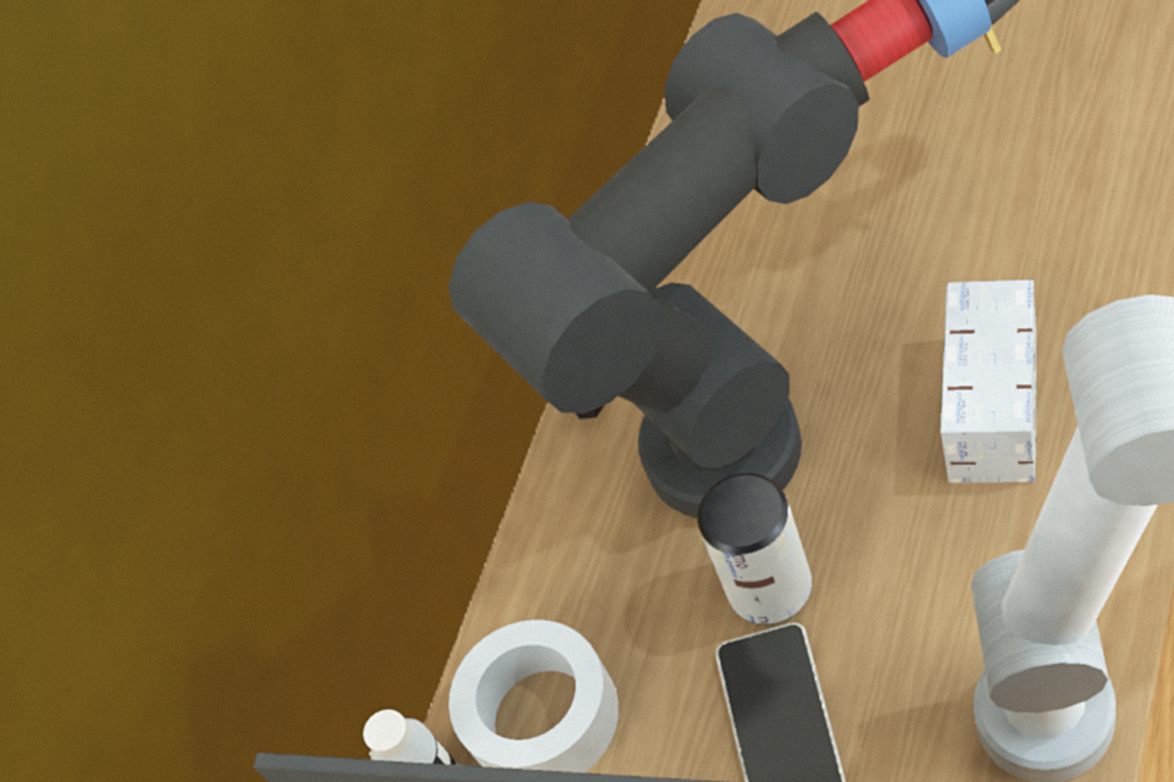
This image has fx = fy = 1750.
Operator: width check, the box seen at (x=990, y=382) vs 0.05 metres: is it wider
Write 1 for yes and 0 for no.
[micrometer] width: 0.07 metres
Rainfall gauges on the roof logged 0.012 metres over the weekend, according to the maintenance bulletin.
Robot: 1.
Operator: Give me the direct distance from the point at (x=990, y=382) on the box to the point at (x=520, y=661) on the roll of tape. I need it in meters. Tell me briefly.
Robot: 0.42 metres
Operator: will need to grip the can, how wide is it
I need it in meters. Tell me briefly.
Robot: 0.07 metres wide.
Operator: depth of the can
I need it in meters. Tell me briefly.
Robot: 1.26 metres.
